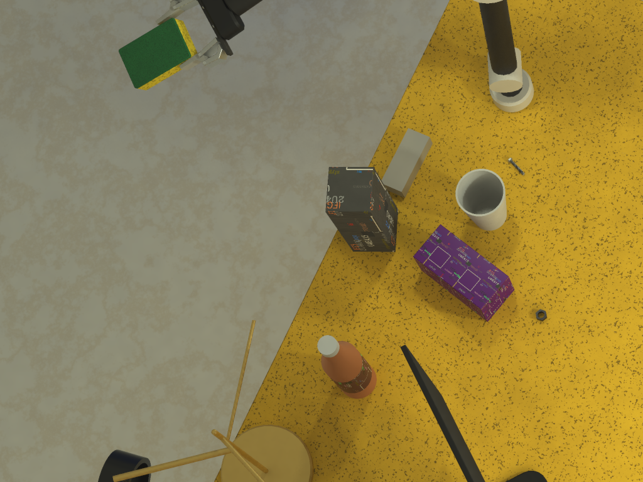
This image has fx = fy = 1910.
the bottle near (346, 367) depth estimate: 288cm
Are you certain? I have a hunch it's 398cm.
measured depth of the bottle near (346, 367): 288cm
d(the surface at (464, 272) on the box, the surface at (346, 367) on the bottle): 25cm
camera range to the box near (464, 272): 297cm
